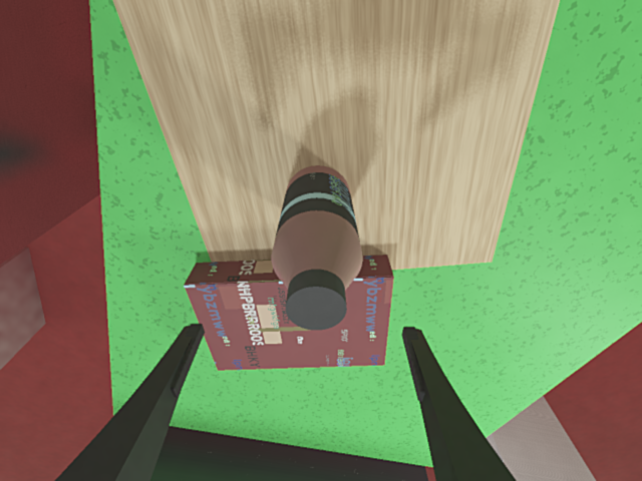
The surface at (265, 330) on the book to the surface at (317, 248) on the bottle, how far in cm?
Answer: 17.3 centimeters
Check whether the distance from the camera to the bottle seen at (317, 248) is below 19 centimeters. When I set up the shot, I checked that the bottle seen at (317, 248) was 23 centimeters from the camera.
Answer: No
